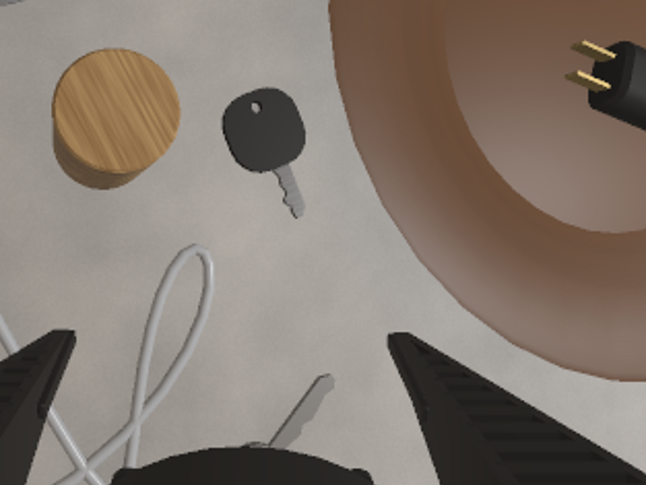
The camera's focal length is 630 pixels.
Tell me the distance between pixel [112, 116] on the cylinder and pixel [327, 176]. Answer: 9.5 centimeters.
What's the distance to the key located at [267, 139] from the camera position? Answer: 21.1 centimeters.
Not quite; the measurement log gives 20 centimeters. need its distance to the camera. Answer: 20 centimeters.
